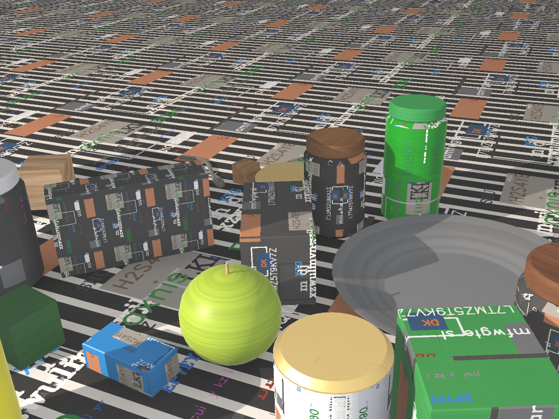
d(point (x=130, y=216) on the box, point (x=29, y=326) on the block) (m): 0.162
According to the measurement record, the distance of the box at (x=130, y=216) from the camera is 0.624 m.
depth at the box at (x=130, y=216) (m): 0.624
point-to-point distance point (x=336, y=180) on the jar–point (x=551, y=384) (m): 0.369
